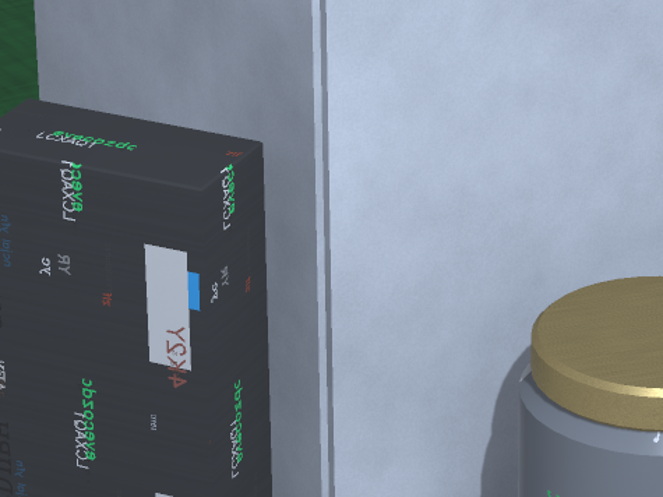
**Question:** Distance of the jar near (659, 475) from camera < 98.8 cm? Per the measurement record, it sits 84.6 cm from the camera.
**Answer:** Yes.

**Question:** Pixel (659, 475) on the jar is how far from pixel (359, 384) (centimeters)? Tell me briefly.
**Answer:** It comes to 8.5 cm.

